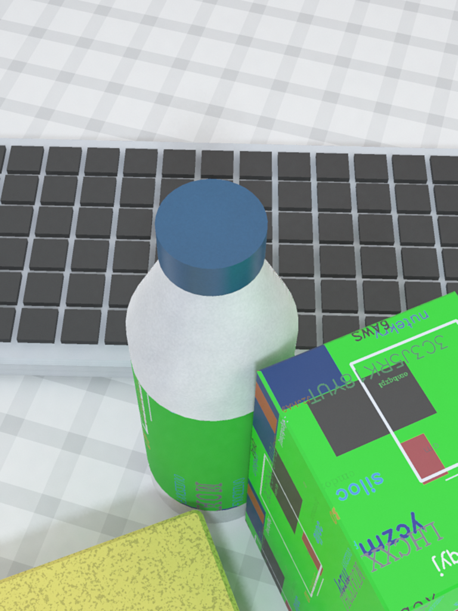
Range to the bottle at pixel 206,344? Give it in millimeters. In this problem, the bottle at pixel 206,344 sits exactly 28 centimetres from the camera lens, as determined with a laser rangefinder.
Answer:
280 mm.
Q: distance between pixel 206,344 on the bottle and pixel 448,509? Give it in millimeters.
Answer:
87 mm.
